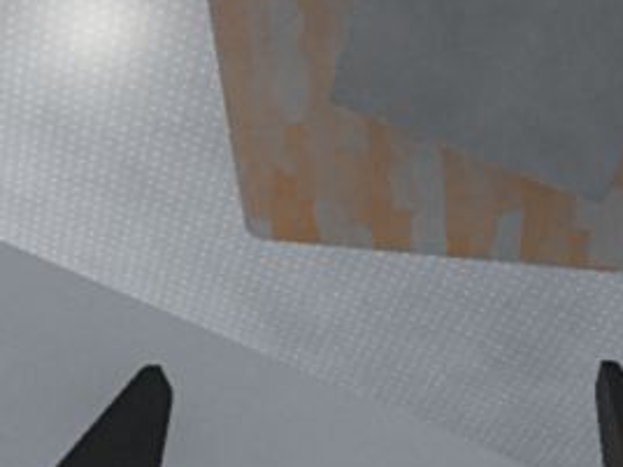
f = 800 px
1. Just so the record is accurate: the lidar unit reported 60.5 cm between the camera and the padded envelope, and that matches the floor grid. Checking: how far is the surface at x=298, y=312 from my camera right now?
Roughly 64.1 cm from the viewpoint.
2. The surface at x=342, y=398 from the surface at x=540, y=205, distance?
I get 117.7 cm.
